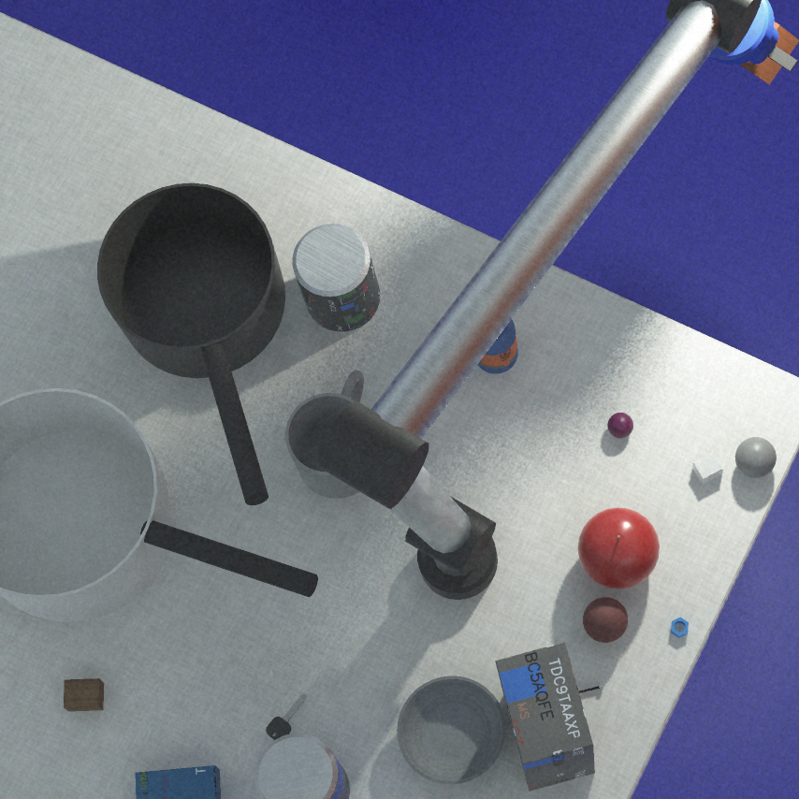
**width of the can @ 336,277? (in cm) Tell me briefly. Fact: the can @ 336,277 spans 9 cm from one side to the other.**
9cm

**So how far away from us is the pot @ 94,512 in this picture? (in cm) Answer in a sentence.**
That's 288cm.

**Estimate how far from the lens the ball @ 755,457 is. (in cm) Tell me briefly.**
Depth: 285cm.

